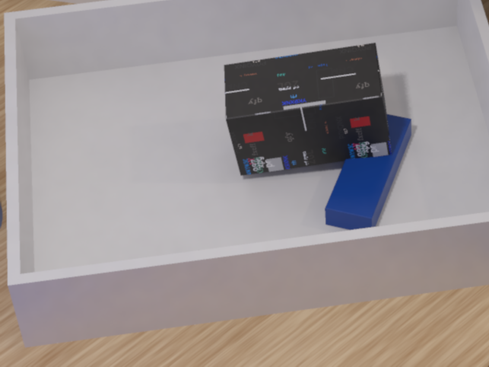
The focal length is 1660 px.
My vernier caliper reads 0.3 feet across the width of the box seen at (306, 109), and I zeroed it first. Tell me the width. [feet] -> The physical width of the box seen at (306, 109) comes out to 0.3 feet.
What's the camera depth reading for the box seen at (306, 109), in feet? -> Seen from the camera, the box seen at (306, 109) lies at a depth of 3.1 feet.
